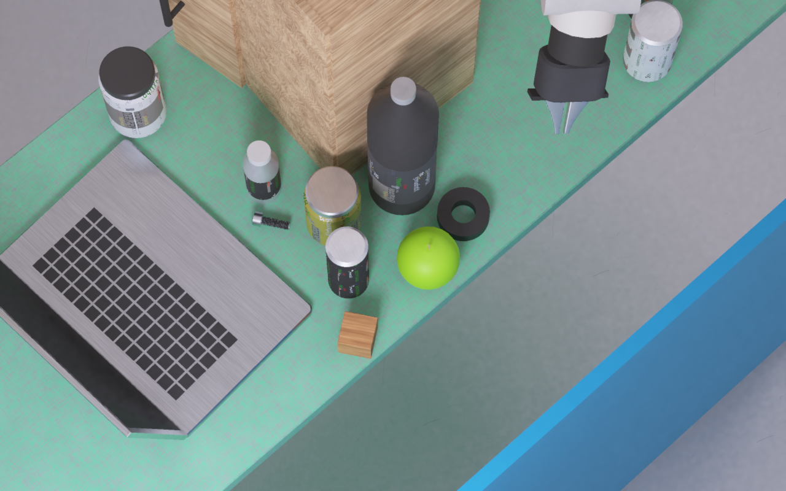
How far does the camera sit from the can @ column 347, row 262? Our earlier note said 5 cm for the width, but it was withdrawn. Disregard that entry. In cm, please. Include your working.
True size ≈ 5.1 cm
Edges: (326, 263), (367, 262)
Apparent size = √((367 - 326)² + (263 - 262)²) = 41 px
Focal length ≈ 2210 px
Distance from the camera = focal length · true size / apparent size = 2210 · 5.1 / 41 = 274.9 cm
